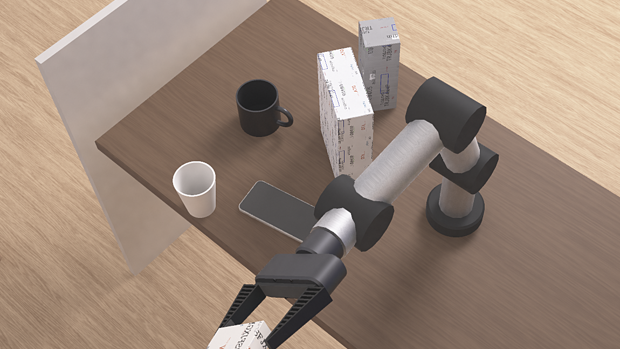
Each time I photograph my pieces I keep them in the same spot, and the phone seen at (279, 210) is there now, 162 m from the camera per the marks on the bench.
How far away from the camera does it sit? It looks closer to 162 centimetres, so I'd double-check that 162 m.
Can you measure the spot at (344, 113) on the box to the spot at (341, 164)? Approximately 13 centimetres.
